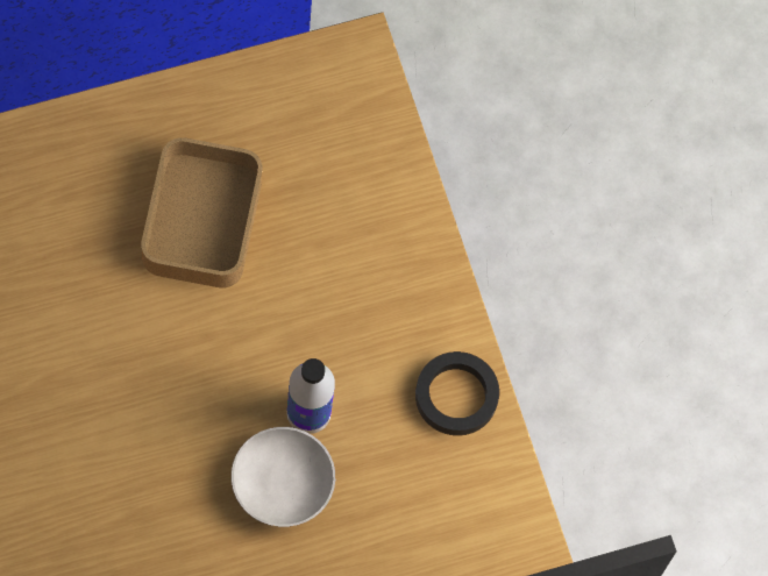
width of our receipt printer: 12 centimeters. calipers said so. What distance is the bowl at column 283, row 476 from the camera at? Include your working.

Physical span: about 13.4 cm
Endpoints: (232, 477), (334, 477)
Span in the image = 334 - 232 = 102 px
Focal length: about 2640 px
Distance = focal length * physical span / span in the image = 2640 * 13.4 / 102 = 346.8 cm
